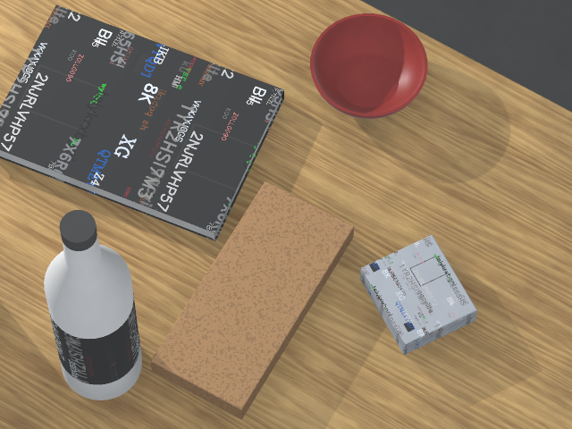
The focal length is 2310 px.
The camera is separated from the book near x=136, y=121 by 2.26 meters.
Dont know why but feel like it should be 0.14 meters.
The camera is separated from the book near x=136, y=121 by 2.26 meters.
